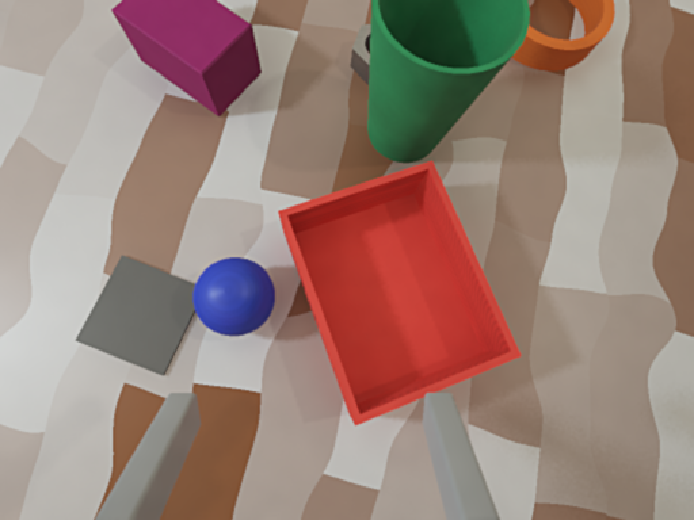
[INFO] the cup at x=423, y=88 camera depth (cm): 20.6
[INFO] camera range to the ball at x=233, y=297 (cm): 22.4
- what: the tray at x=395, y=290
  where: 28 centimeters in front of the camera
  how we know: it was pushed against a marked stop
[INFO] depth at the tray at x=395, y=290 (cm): 28
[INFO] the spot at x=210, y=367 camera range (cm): 26.2
